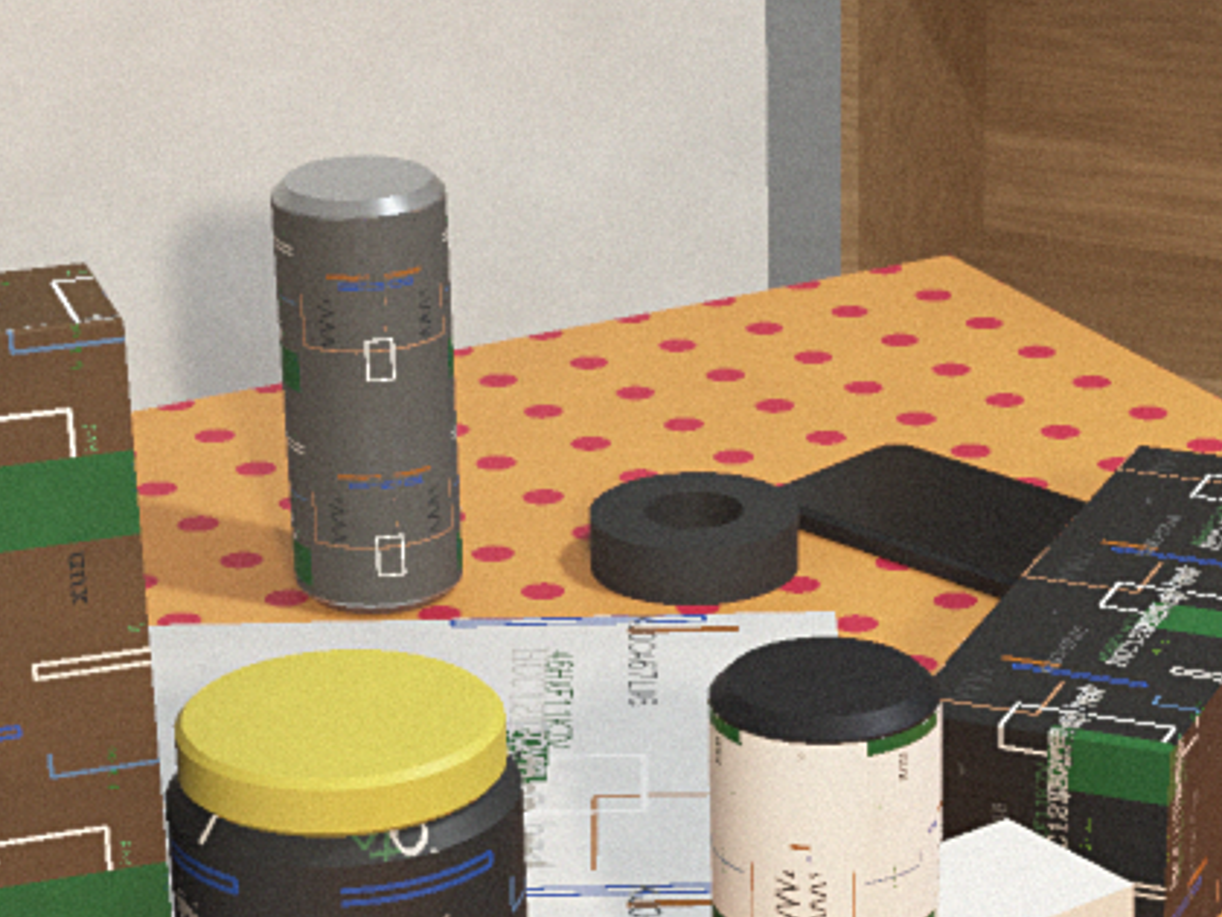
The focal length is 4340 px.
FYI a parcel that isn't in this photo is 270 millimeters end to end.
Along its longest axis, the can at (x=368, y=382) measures 140 millimeters.
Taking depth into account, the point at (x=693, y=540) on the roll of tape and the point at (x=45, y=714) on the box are 395 millimeters apart.
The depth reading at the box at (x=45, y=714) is 997 millimeters.
